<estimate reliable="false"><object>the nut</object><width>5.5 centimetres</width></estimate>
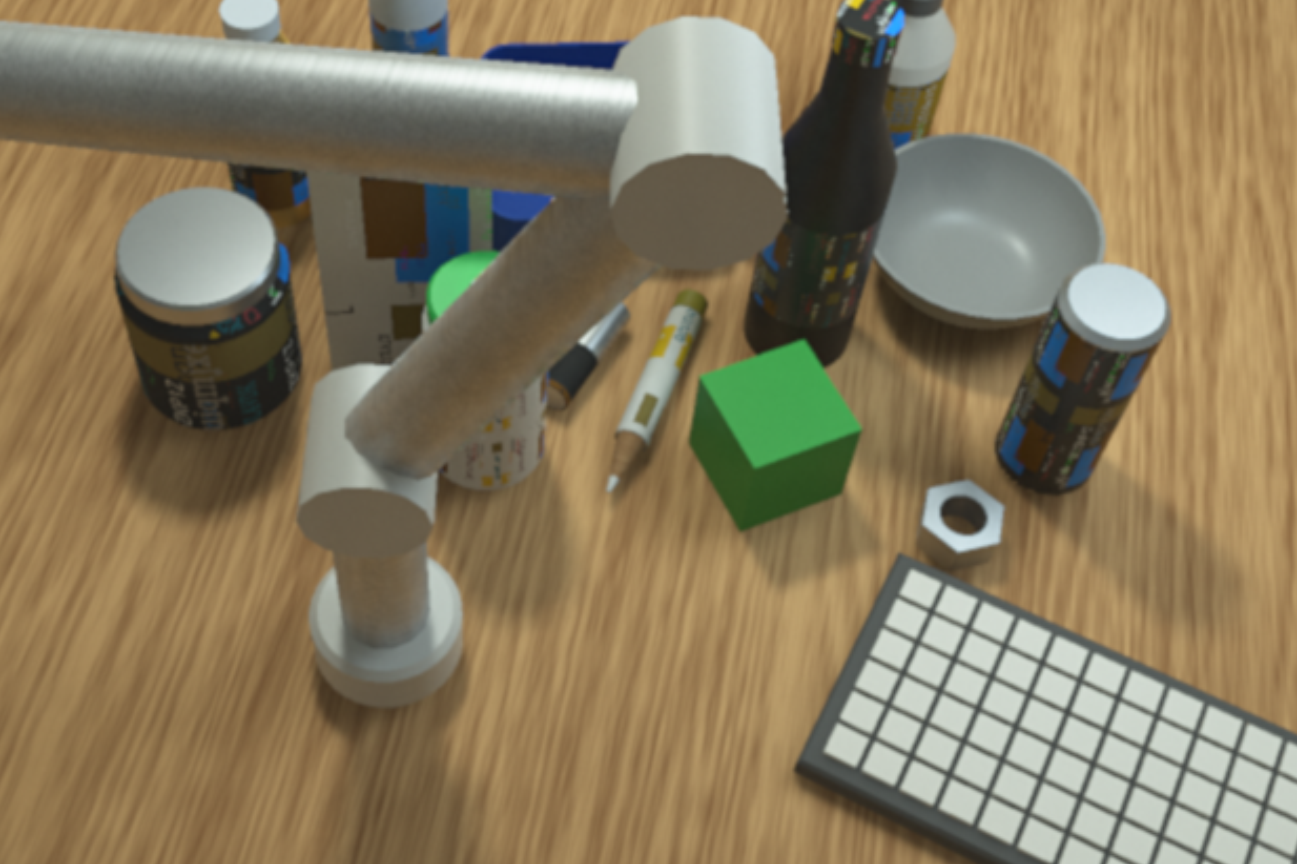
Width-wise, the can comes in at 5.2 centimetres.
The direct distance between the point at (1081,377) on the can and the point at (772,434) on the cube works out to 14.9 centimetres.
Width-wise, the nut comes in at 4.1 centimetres.
